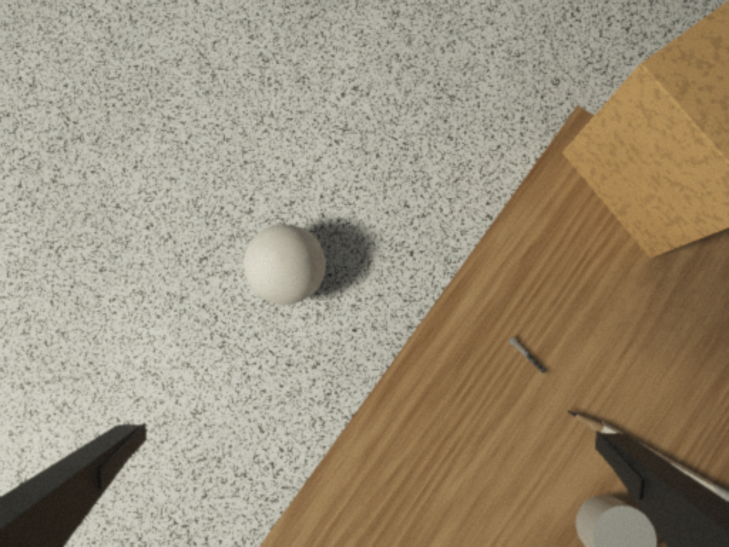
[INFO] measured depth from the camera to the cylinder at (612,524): 26.8 centimeters.
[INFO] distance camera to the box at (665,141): 24.2 centimeters.
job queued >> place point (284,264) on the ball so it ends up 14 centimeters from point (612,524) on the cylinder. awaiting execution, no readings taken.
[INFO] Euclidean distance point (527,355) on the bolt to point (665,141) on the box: 12.5 centimeters.
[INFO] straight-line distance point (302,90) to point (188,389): 18.5 centimeters.
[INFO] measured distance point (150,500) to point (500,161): 27 centimeters.
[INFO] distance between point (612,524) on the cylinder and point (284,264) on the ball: 20.3 centimeters.
